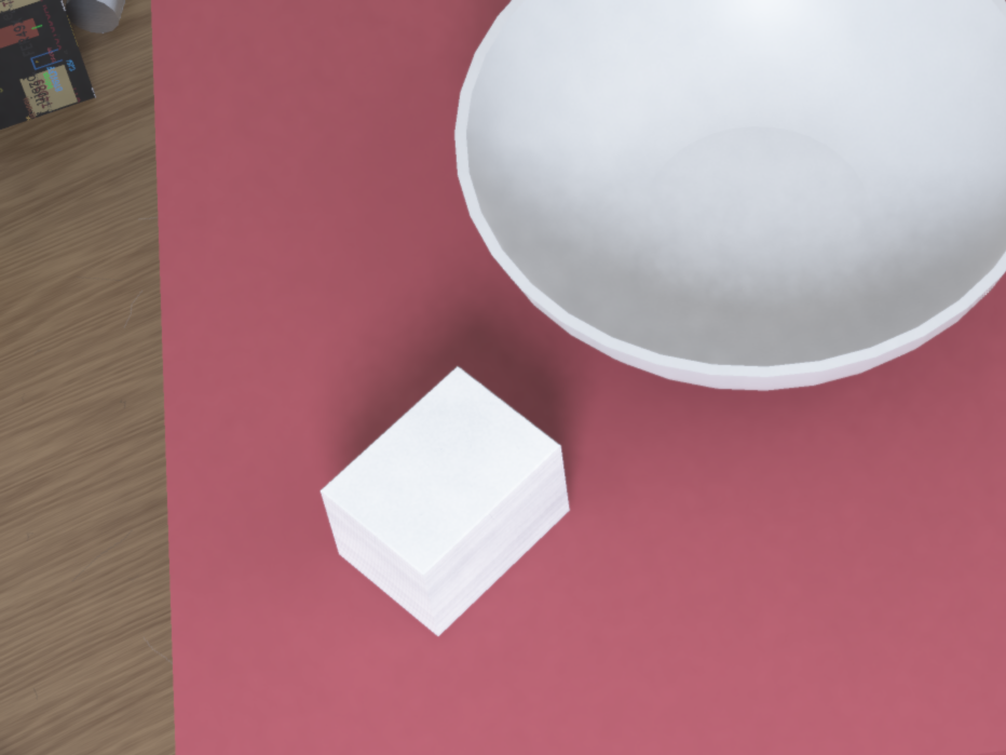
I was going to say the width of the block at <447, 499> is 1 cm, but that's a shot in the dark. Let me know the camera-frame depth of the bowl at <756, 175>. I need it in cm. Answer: 72.4
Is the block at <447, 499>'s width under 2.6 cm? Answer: no
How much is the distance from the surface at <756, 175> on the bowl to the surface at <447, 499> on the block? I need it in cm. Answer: 14.7
